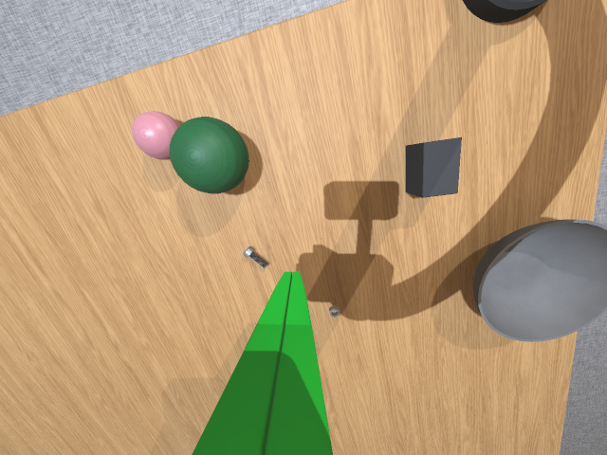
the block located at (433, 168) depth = 190 mm
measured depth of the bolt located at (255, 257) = 253 mm
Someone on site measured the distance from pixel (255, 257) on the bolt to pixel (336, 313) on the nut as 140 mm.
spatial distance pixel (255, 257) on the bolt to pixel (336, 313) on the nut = 140 mm
